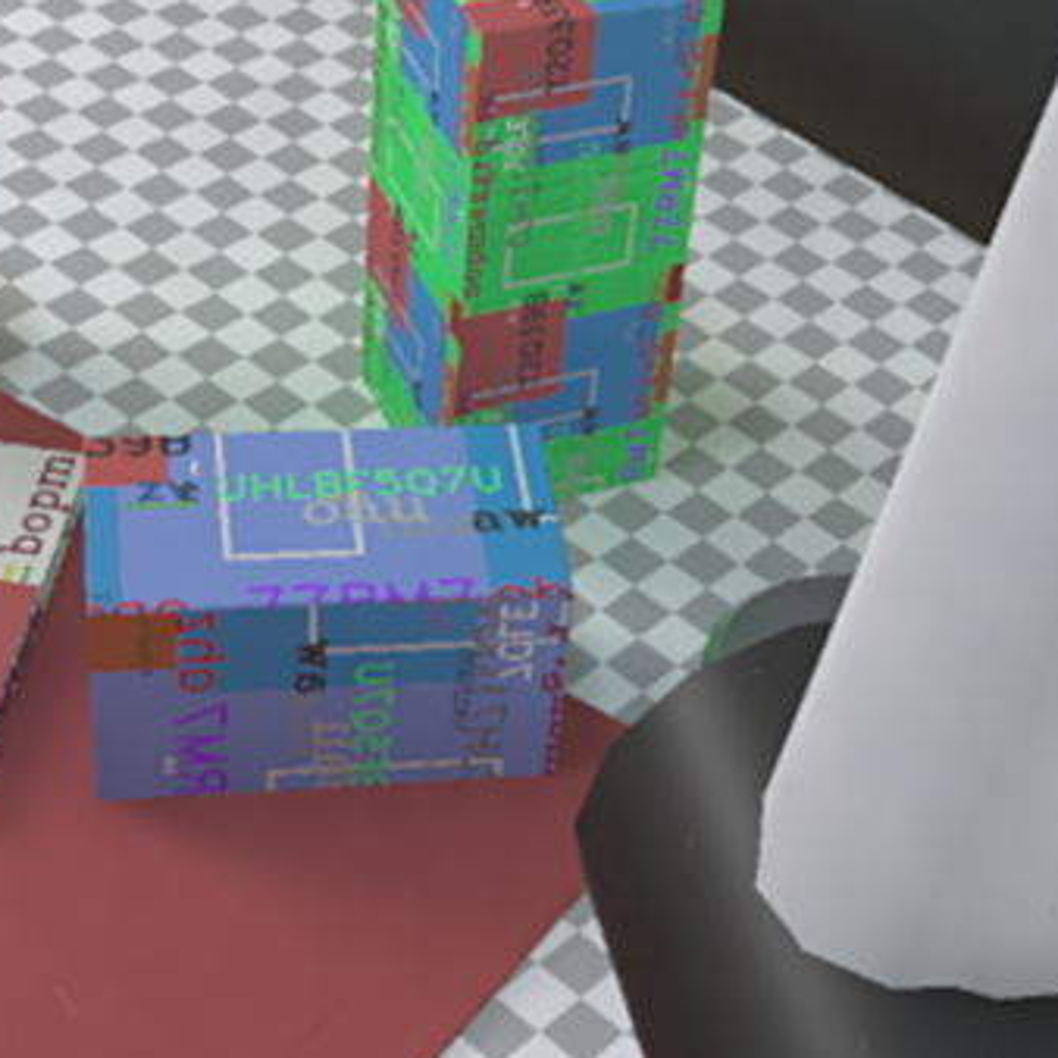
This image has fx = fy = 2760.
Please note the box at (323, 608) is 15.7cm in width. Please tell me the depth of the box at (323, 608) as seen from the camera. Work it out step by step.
Physical size = 15.7 cm (given)
Endpoints: (88, 618), (570, 602)
Size in pixels = √((570 − 88)² + (618 − 602)²) = 482 px
Distance from the camera = focal length × physical size / size in pixels = 2760 × 15.7 / 482 = 89.9 cm
